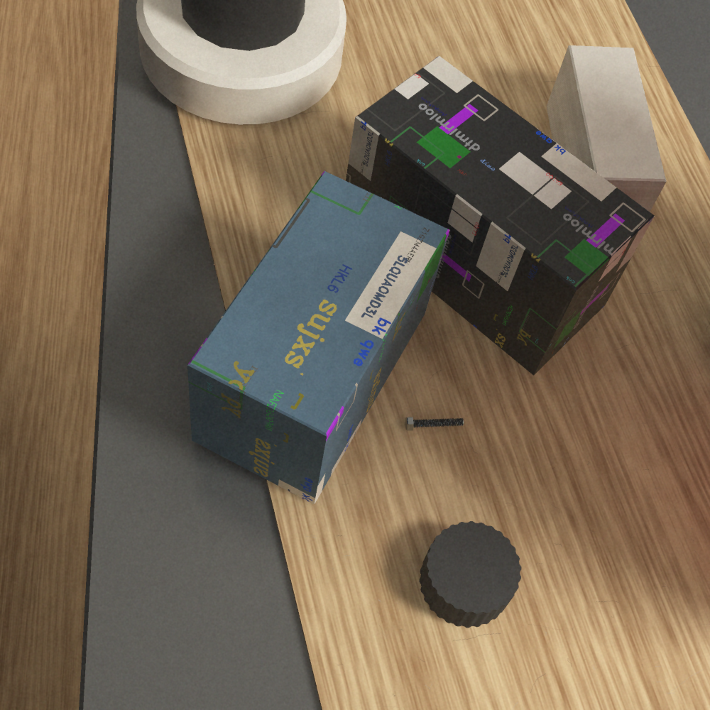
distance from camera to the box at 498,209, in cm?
49.2 centimeters

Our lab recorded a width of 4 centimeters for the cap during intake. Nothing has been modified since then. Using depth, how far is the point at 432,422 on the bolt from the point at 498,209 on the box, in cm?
10.4 centimeters

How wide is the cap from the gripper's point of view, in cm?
4 centimeters

